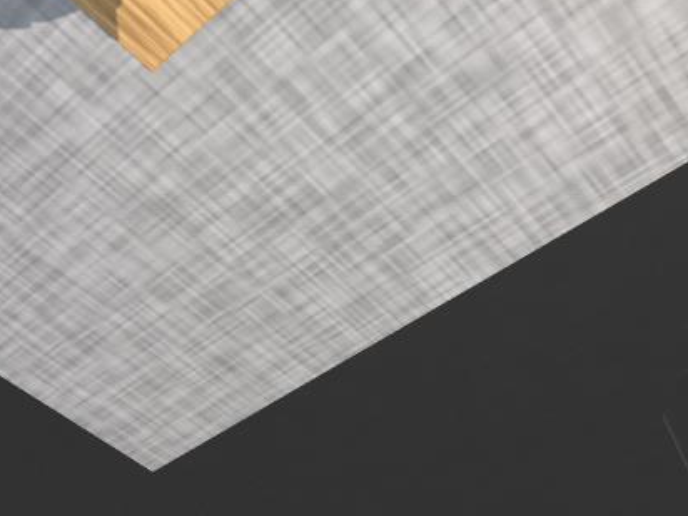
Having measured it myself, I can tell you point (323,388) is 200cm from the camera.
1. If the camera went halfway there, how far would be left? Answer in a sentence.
That comes to 100cm.
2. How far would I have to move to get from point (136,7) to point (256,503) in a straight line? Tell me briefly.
Straight line: 208.1cm.
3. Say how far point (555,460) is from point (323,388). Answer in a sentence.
I get 66.1cm.
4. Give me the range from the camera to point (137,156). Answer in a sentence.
The camera is 51cm from point (137,156).
